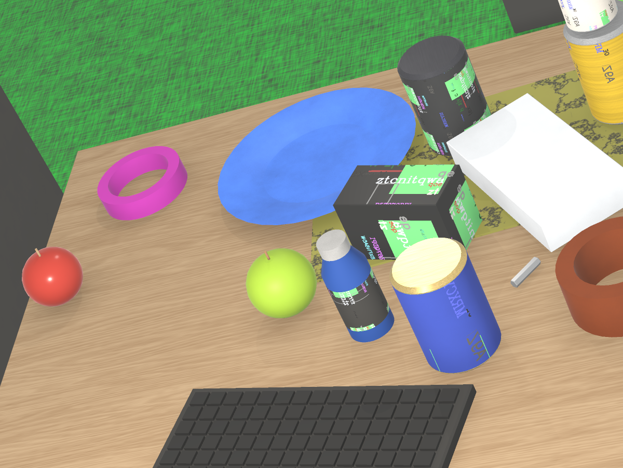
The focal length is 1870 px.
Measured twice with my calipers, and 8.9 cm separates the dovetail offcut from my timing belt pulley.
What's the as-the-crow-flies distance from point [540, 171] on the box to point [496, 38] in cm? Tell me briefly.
Roughly 166 cm.
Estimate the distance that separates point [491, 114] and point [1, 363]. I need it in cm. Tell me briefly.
Just about 62 cm.
